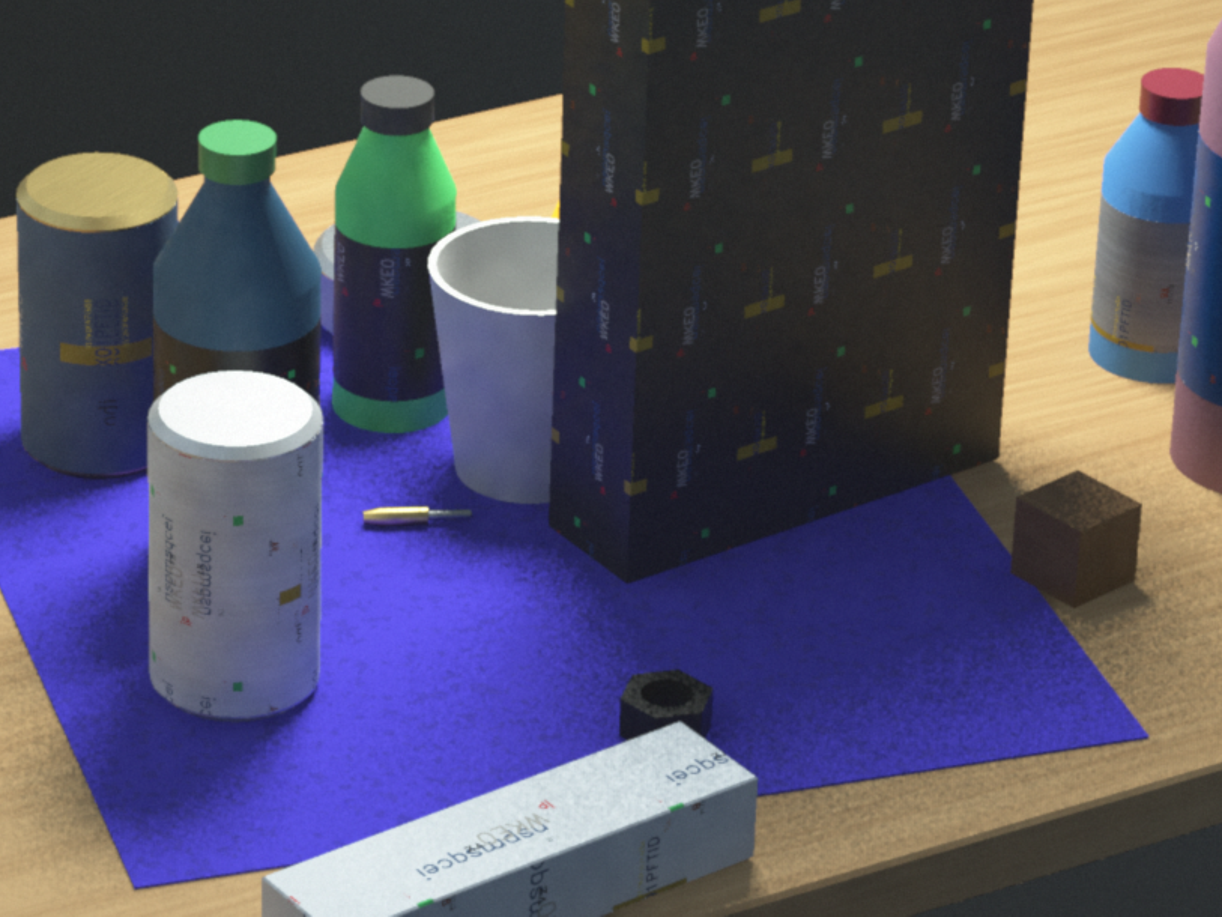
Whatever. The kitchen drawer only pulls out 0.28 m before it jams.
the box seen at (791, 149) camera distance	2.2 m
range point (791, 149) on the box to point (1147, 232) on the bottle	0.24 m
